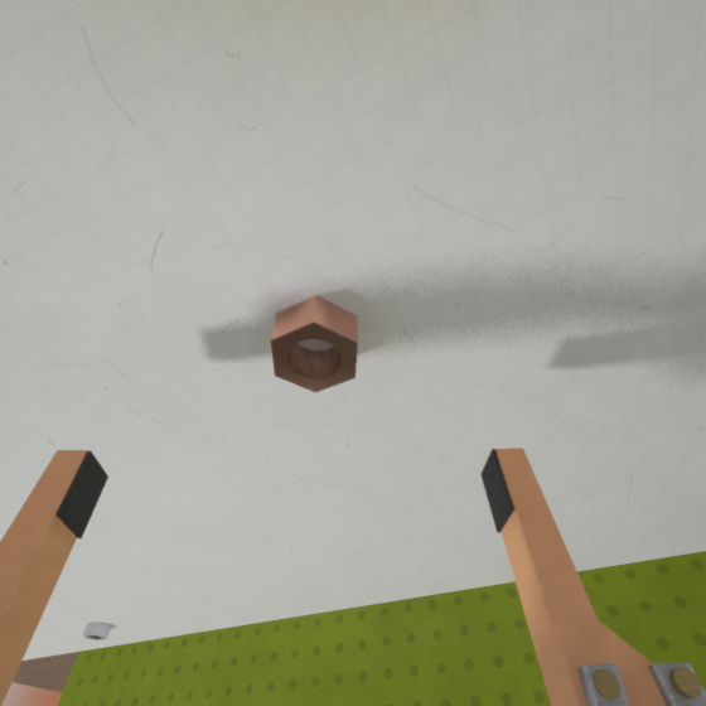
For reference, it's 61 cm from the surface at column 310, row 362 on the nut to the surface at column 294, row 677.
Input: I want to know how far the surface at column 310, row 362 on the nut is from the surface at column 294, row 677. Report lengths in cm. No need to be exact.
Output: 61 cm
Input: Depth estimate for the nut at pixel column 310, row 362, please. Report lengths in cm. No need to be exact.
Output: That's 14 cm.
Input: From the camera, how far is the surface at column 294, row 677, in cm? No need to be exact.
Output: That's 56 cm.
